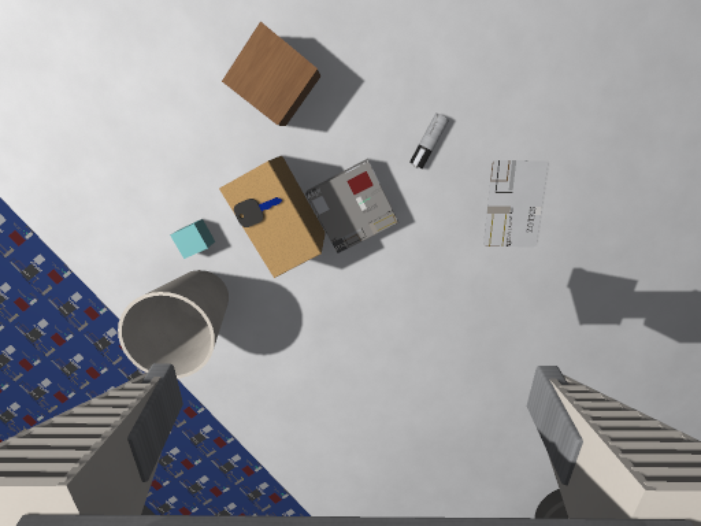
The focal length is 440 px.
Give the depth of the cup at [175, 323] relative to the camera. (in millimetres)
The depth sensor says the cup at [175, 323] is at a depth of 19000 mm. That 19000 mm doesn't fit this picture. I'd estimate 443 mm.
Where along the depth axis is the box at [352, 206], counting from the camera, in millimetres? Around 411 mm.
